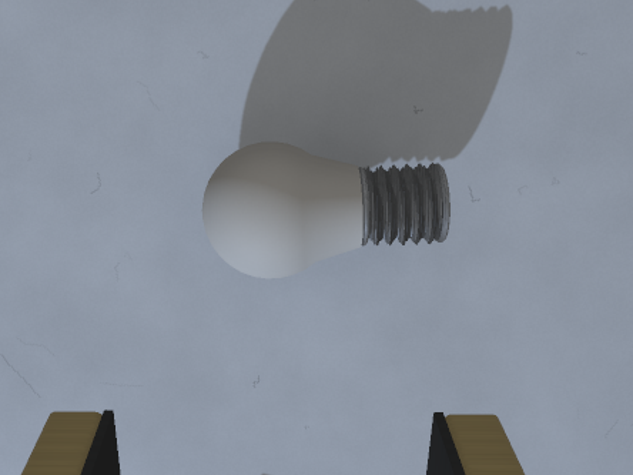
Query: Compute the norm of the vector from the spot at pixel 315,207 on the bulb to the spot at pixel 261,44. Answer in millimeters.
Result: About 65 millimetres.
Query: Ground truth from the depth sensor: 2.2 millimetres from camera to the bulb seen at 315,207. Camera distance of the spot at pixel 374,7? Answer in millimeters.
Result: About 215 millimetres.
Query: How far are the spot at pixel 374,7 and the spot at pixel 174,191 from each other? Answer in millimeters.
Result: About 92 millimetres.
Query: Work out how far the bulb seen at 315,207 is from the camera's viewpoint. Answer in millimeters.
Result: I think there's been a mix-up: it looks like 190 millimetres, not 2.2 millimetres.
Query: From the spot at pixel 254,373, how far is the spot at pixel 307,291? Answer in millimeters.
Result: About 37 millimetres.
